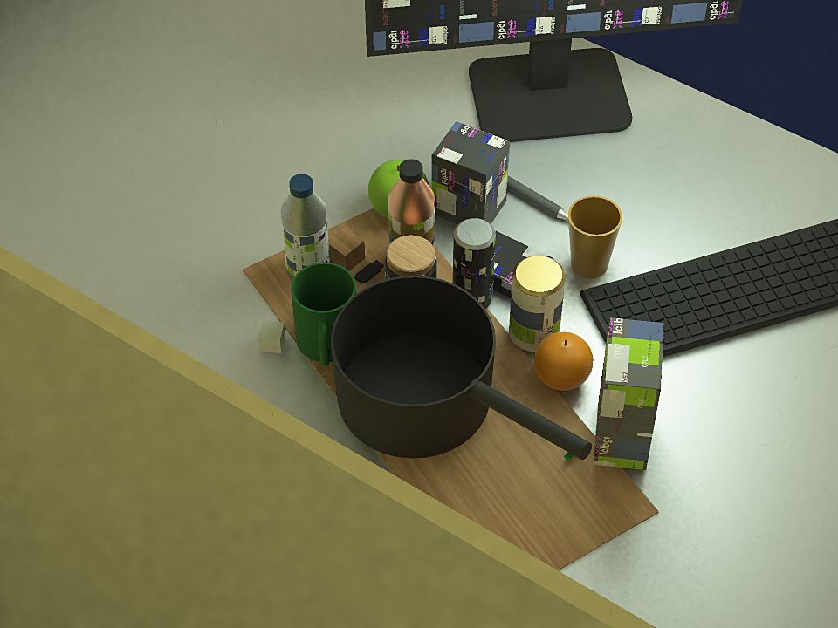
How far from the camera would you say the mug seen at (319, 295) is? Roughly 2.22 m from the viewpoint.
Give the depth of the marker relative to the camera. Looks like 2.36 m.
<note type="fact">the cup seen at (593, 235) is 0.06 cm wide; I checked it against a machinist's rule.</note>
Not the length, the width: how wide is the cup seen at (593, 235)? 0.06 cm can't be right. It looks like about 0.06 m.
